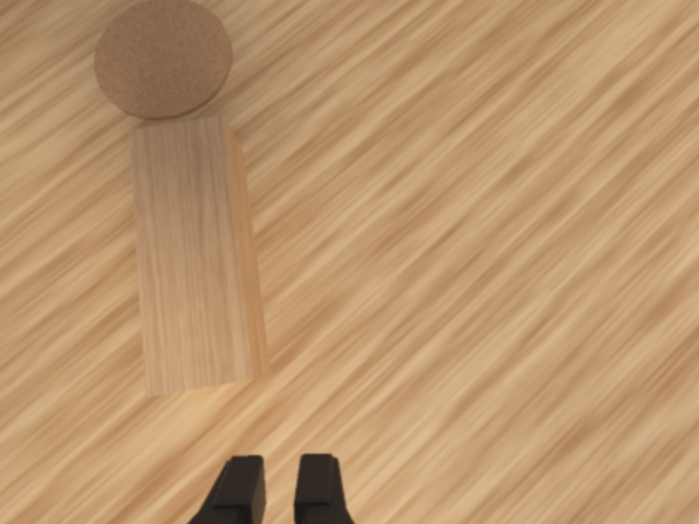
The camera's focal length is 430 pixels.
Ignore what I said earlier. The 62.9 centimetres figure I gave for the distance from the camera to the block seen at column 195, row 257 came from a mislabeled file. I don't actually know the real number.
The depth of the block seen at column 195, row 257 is 22.3 centimetres.
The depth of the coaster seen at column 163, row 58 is 29.4 centimetres.
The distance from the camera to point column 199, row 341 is 21.4 centimetres.
